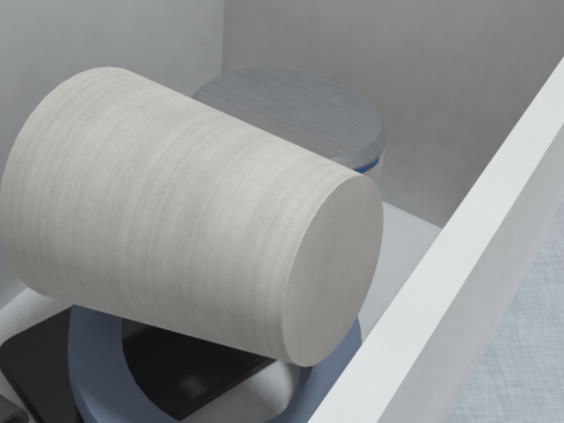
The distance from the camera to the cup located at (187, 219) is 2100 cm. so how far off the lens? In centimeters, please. 2100 cm can't be right. It looks like about 22.6 cm.
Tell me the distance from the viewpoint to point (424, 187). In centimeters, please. Maybe 41.5 cm.
